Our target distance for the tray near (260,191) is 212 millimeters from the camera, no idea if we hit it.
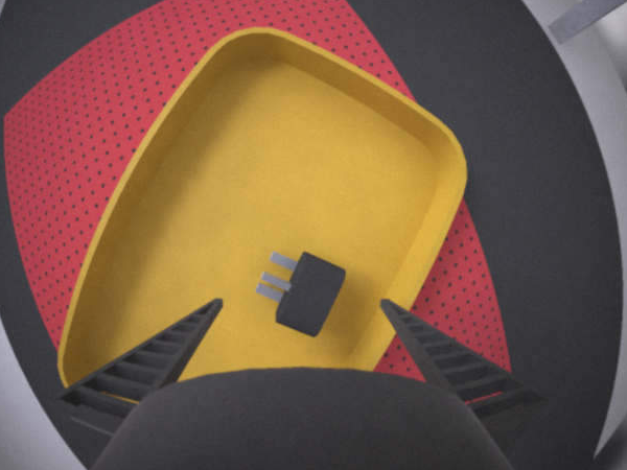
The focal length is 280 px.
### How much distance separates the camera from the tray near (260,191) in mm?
179 millimeters

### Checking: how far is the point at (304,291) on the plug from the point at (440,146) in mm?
138 millimeters

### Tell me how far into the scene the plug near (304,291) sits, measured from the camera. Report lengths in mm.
150 millimeters

